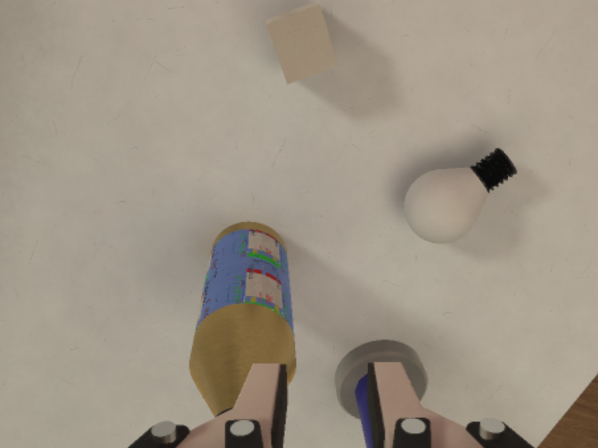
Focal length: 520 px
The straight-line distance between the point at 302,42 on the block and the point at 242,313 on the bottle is 174 millimetres.
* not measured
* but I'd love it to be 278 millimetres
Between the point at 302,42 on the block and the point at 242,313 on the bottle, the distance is 174 millimetres.
